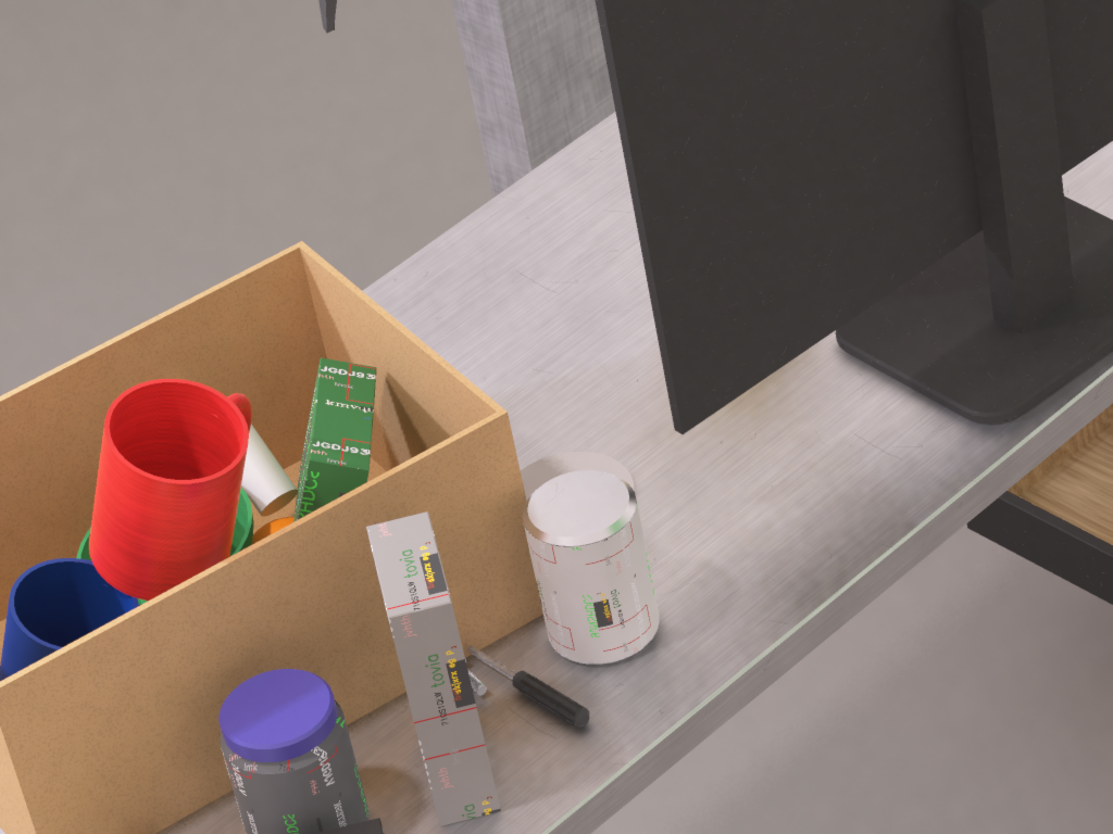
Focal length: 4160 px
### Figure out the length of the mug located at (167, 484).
0.14 metres

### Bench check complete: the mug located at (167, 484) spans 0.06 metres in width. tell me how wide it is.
0.06 metres

